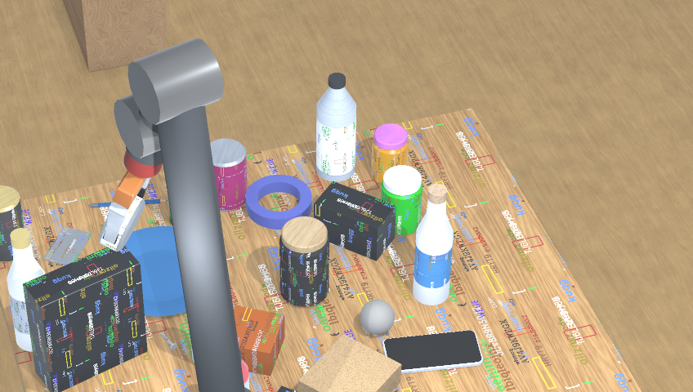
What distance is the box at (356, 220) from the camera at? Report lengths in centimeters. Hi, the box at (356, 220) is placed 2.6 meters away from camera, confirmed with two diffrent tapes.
260 centimeters
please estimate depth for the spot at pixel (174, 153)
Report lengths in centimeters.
193 centimeters
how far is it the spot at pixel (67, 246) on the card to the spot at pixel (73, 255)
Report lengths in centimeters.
2 centimeters
